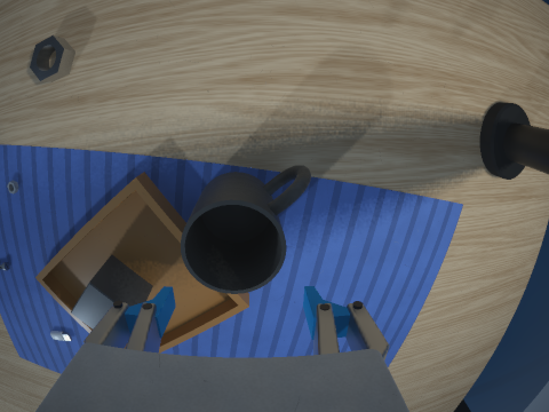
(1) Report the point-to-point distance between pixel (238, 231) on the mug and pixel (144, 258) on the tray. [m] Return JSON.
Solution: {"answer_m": 0.1}
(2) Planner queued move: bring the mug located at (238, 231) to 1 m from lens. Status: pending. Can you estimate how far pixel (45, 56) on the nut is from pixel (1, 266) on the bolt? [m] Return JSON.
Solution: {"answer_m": 0.27}
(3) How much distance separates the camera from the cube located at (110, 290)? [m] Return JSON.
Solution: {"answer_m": 0.218}
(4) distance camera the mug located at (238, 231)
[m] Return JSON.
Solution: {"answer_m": 0.259}
